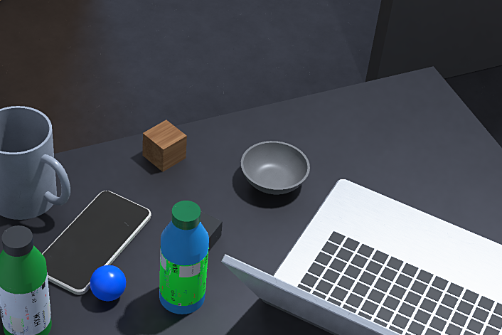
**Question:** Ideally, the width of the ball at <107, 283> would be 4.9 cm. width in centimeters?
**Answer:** about 3.8 cm

